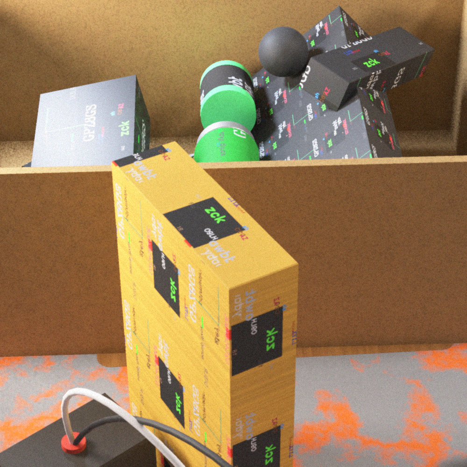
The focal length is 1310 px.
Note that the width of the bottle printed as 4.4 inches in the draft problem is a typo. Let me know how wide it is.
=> 2.3 inches
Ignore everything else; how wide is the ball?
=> 2.2 inches
